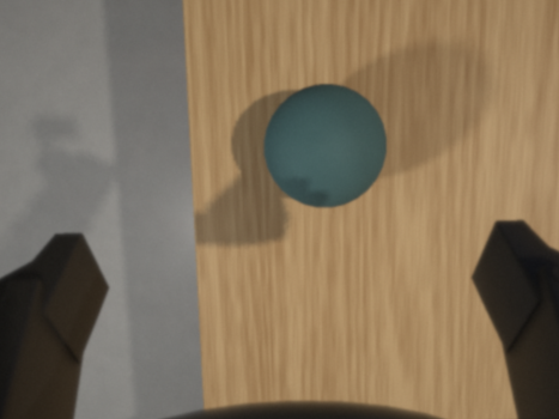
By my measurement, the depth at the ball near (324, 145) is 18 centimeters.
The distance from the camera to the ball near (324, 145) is 18 centimeters.
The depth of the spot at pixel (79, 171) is 111.7 centimeters.
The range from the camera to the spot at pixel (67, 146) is 111.4 centimeters.
